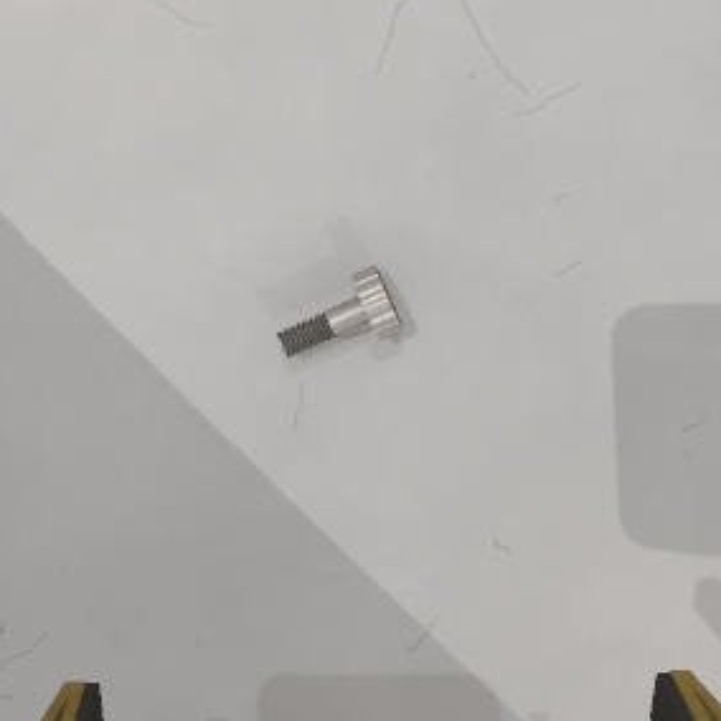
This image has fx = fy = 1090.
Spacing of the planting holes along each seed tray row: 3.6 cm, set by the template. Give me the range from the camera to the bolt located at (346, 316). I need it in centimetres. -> Its depth is about 21.7 cm.
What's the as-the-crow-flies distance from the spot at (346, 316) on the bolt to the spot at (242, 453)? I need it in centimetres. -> Straight line: 4.2 cm.
